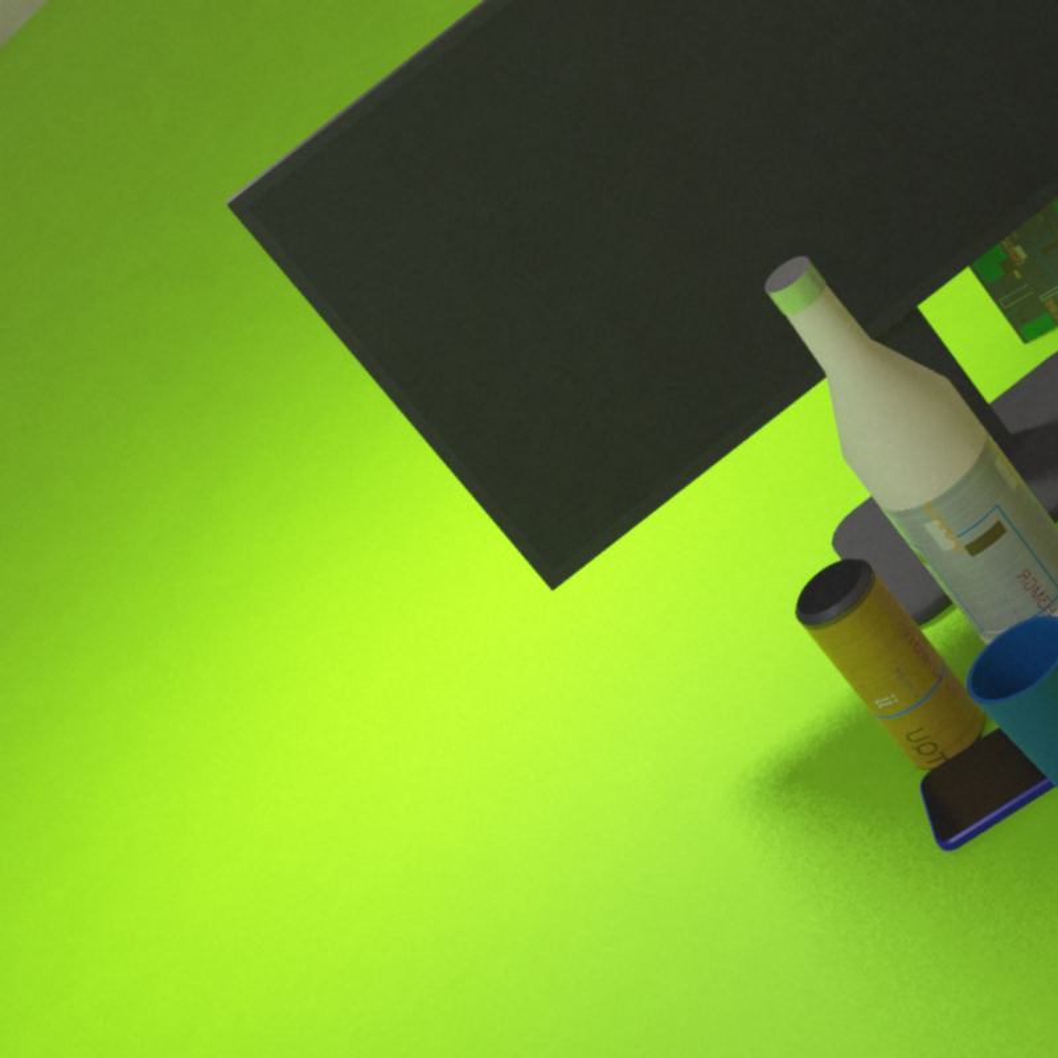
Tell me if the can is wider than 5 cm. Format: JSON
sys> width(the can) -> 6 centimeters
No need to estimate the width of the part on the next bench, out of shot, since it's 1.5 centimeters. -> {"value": true}
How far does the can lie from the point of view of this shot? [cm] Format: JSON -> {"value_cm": 234}
